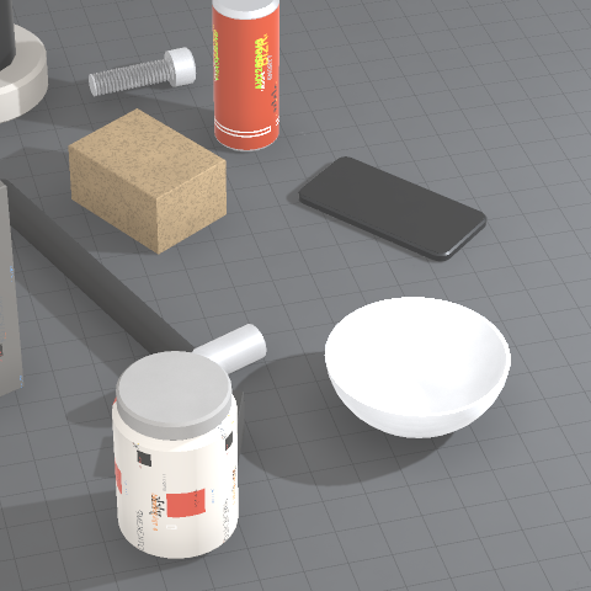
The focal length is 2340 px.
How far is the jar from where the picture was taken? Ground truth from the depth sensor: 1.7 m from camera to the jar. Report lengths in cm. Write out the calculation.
Distance from the camera = 170.0 cm, as given
Answer: 170.0 cm
